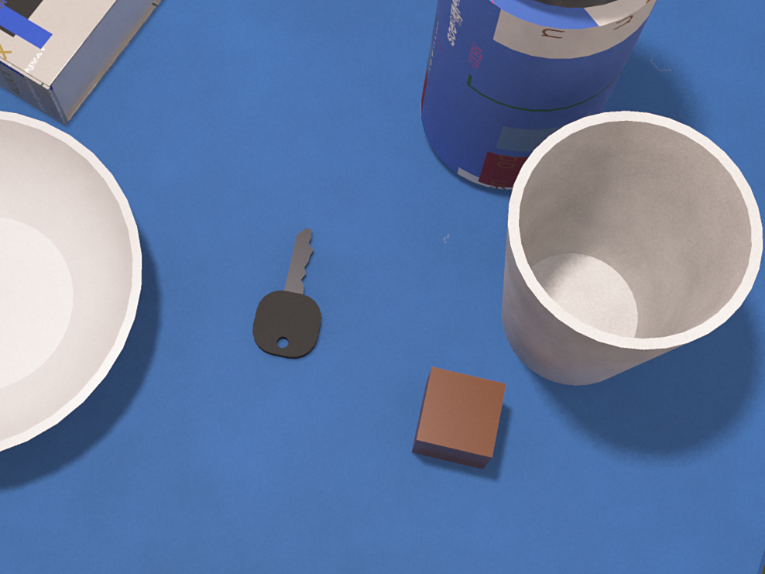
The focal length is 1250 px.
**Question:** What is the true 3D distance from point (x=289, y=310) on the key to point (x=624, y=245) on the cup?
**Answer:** 11.6 cm

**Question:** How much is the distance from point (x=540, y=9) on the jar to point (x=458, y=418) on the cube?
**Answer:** 13.8 cm

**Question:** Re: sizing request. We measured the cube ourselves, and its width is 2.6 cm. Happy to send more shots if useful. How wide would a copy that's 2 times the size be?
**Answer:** 5.2 cm

